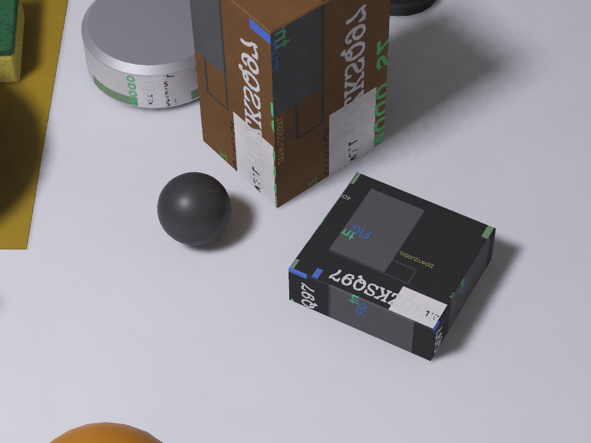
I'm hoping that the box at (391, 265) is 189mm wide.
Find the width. 88mm
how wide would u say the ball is 39mm
